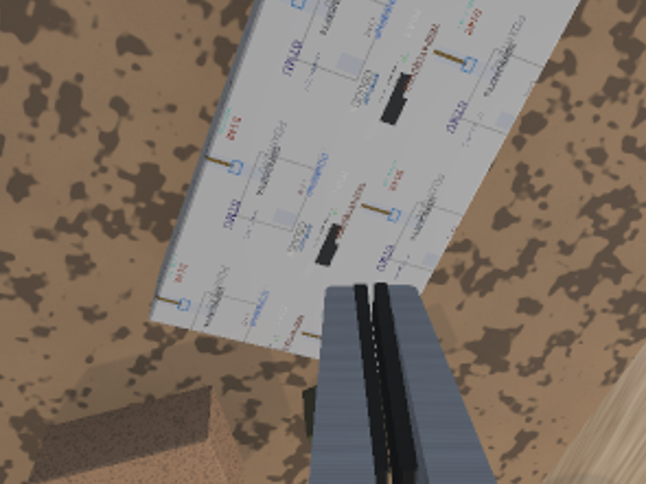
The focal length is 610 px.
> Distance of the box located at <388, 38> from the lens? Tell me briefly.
The range from the camera to the box located at <388, 38> is 15.7 centimetres.
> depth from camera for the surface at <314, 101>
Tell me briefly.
Along the camera's viewing axis, the surface at <314, 101> is 16.5 centimetres out.
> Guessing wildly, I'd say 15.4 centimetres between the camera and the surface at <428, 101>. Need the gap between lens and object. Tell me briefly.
The distance from the camera to the surface at <428, 101> is 16.8 centimetres.
